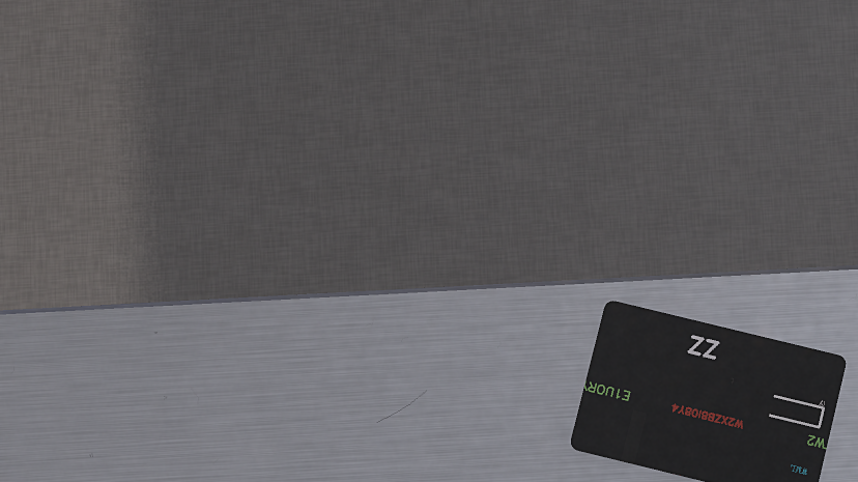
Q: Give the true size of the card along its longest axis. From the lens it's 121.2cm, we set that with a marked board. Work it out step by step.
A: Distance from the camera = 121.2 cm (from the question)
Endpoints: (588, 373), (829, 432)
Span in pixels = √((829 − 588)² + (432 − 373)²) = 248 px
Focal length ≈ 2560 px
Physical span = distance from the camera × span in pixels ÷ focal length = 121.2 × 248 ÷ 2560 = 11.7 cm
